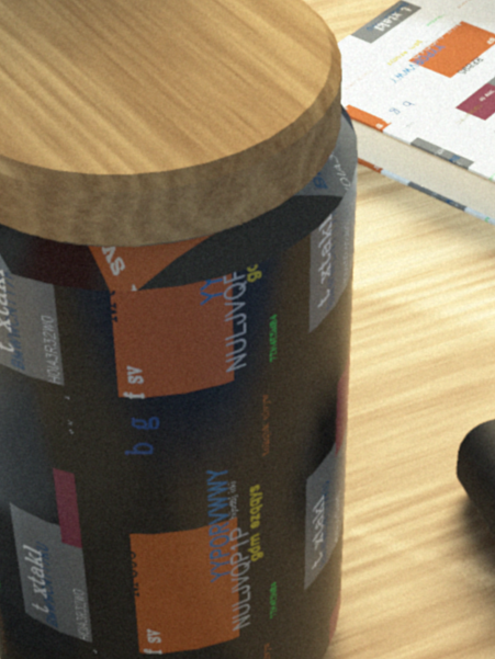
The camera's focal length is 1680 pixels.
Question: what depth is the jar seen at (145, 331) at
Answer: Around 11.2 in.

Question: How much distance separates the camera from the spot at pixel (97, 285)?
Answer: About 10.9 in.

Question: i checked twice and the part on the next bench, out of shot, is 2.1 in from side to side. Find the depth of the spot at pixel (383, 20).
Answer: Estimated at 22 in.

